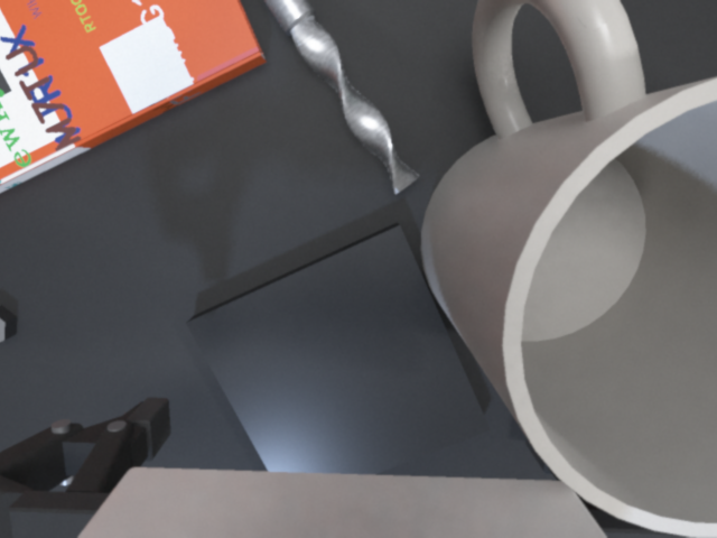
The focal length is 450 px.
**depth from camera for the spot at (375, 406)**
17.1 cm

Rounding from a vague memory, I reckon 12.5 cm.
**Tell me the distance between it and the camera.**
17.1 cm

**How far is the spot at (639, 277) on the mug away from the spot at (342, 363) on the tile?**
10.9 cm

